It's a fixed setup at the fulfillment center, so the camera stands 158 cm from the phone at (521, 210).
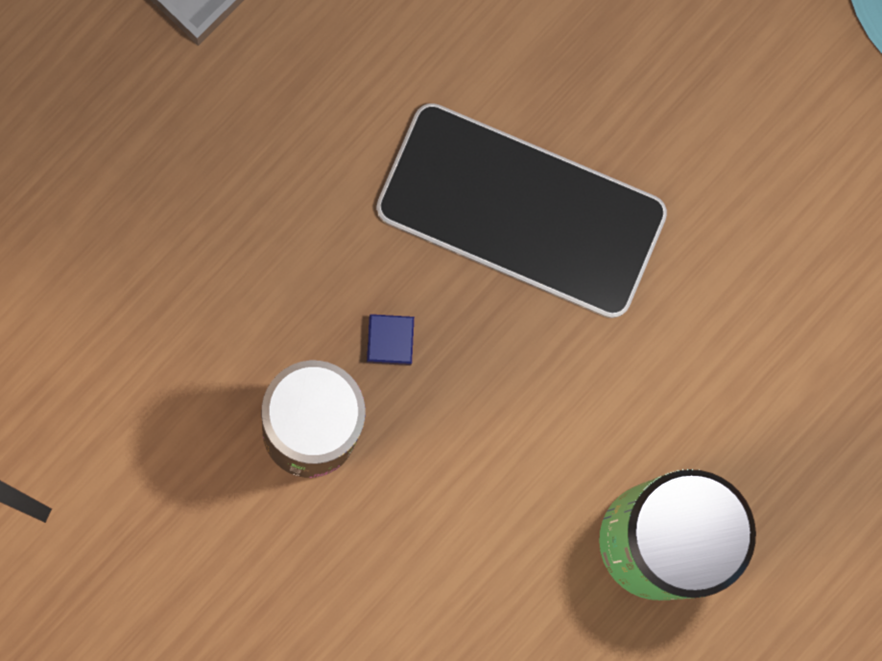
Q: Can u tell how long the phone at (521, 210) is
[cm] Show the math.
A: Depth: about 158.0 cm (your figure)
Edges: (397, 157), (646, 263)
Apparent span = sqrt((646 - 397)^2 + (263 - 157)^2) = 271 px
Focal length: about 2540 px
Physical span = depth * apparent span / focal length = 158.0 * 271 / 2540 = 16.9 cm
